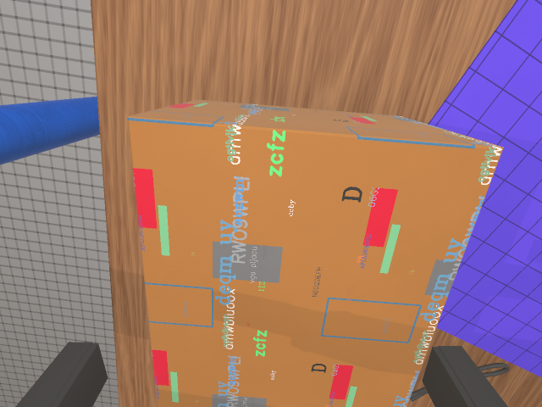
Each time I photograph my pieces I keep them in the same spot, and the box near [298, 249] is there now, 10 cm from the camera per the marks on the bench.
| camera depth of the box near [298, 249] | 10 cm |
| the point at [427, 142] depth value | 8.6 cm |
